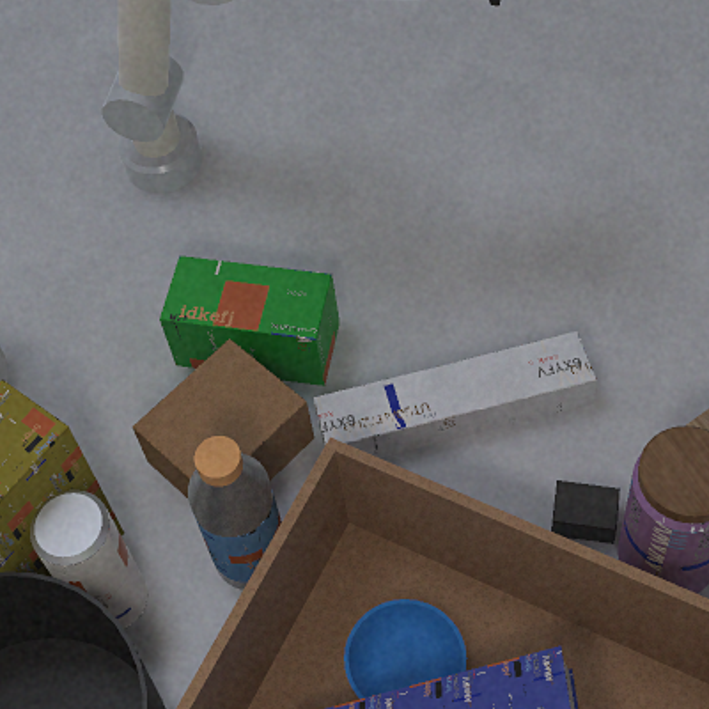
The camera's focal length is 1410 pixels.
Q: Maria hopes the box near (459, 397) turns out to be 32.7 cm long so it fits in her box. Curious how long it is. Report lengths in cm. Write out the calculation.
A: Distance ≈ 104.2 cm
Endpoints: (321, 433), (591, 366)
Size in the image = √((591 − 321)² + (433 − 366)²) = 278 px
Physical size = distance × size in the image ÷ focal length = 104.2 × 278 ÷ 1410 = 20.5 cm
